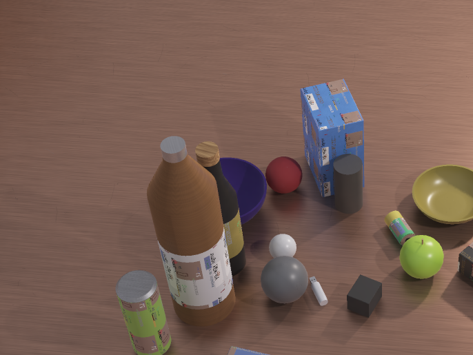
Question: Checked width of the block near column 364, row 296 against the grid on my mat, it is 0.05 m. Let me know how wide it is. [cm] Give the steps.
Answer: Real size = 5.0 cm (given)
No estimate is needed, so the answer is 5.0 cm.
